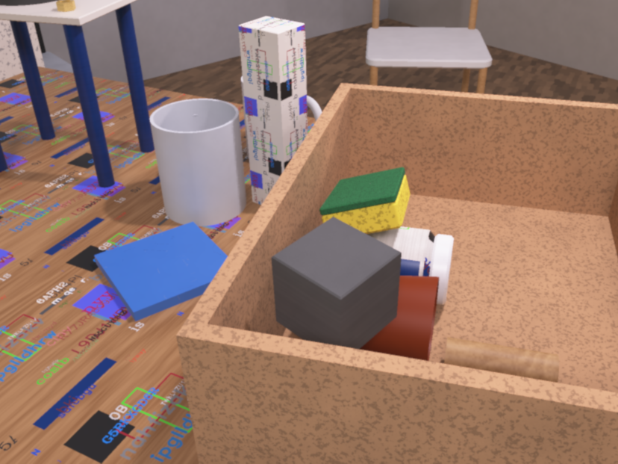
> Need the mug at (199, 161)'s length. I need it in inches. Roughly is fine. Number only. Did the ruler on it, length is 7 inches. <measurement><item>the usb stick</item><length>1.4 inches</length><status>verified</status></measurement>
7
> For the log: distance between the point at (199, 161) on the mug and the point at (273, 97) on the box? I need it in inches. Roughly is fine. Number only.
5
